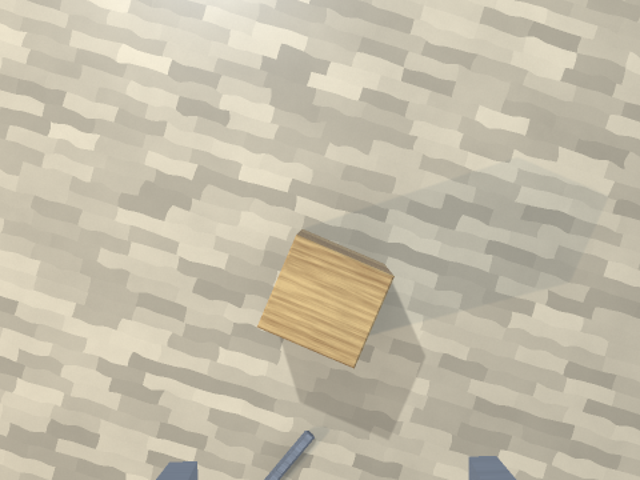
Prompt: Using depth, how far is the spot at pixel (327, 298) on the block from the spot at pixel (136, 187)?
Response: Approximately 5.2 inches.

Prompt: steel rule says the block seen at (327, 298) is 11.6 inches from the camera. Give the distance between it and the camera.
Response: 11.6 inches.

